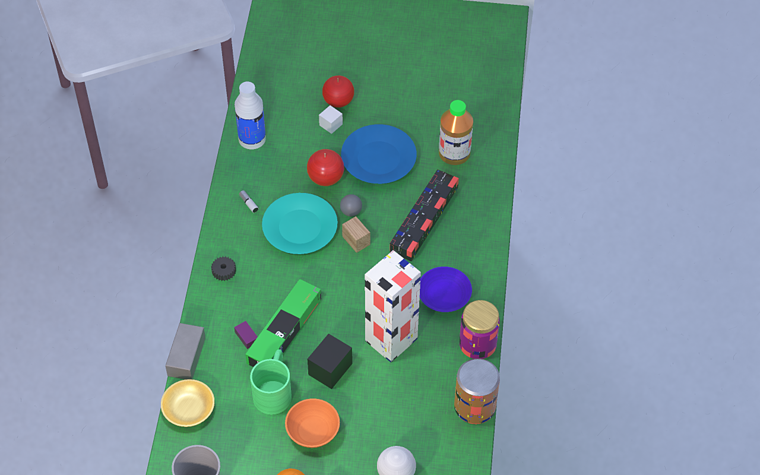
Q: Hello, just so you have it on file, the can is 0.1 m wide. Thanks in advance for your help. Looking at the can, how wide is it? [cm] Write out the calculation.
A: Physical size ≈ 10.0 cm (your figure)
Answer: 10.0 cm
